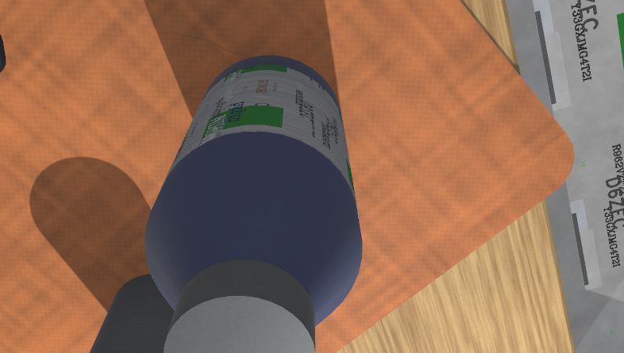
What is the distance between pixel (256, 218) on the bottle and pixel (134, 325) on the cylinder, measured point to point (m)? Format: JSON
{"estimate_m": 0.124}

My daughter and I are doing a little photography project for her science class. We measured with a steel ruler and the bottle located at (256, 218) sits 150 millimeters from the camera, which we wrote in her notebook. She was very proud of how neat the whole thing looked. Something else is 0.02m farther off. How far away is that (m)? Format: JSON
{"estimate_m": 0.17}

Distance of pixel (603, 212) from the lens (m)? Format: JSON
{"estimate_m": 1.029}

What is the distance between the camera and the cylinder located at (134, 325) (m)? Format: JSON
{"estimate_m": 0.254}

